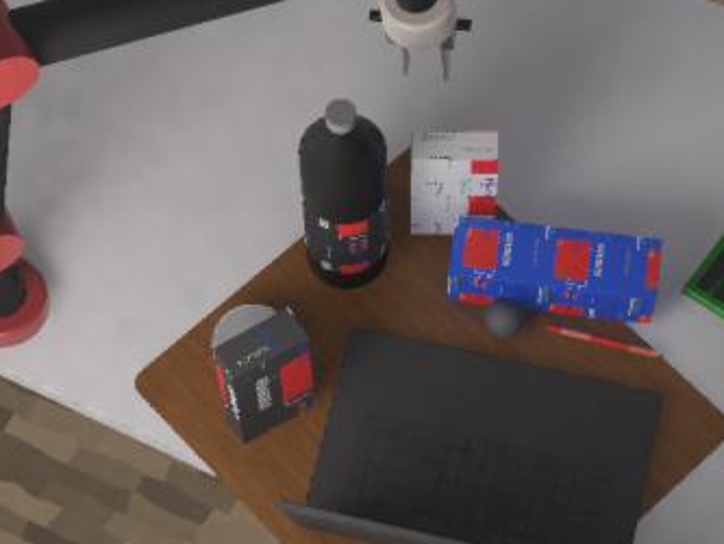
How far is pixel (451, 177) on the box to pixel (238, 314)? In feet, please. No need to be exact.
roughly 1 foot
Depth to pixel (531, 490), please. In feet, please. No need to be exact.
roughly 8 feet
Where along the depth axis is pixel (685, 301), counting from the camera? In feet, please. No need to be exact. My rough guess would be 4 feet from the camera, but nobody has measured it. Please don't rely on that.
roughly 8 feet
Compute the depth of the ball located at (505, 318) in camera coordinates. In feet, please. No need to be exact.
roughly 8 feet
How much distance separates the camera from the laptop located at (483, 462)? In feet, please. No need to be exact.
roughly 8 feet
